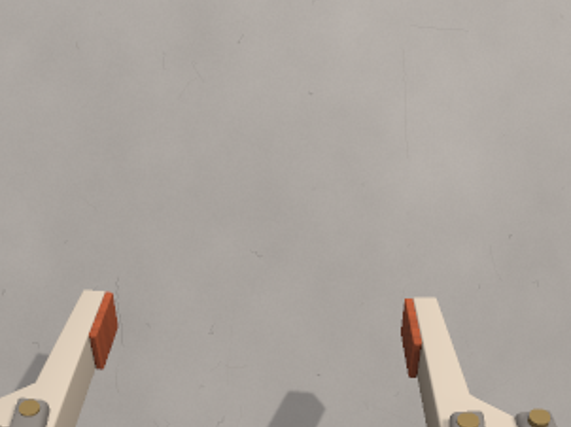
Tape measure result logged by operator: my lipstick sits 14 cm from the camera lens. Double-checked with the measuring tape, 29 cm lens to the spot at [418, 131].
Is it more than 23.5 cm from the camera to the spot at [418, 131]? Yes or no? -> yes
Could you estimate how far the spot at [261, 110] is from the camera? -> 28.2 cm
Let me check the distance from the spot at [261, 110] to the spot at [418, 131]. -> 6.7 cm
